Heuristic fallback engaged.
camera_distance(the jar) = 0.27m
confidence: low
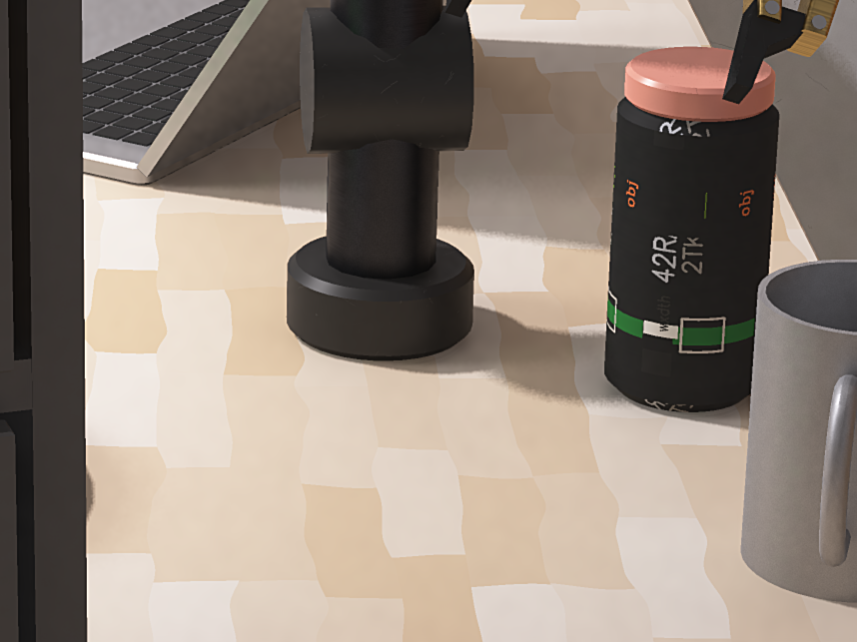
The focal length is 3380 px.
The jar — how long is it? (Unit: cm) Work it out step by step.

Depth ~ 149.4 cm
Edge pixels: (678, 411), (702, 47)
Span in pixels = sqrt((702 - 678)**2 + (411 - 47)**2) = 365 px
Physical span = depth * span in pixels / focal length = 149.4 * 365 / 3380 = 16.1 cm
